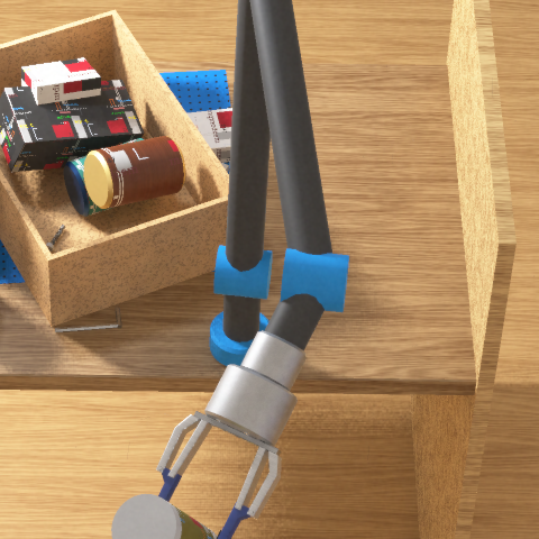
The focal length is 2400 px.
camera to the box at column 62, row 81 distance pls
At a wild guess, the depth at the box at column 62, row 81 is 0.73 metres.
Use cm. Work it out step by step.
True size ≈ 9.4 cm
Edges: (26, 86), (98, 75)
Size in pixels = √((98 - 26)² + (86 - 75)²) = 73 px
Depth = focal length × true size / size in pixels = 2400 × 9.4 / 73 = 309.0 cm
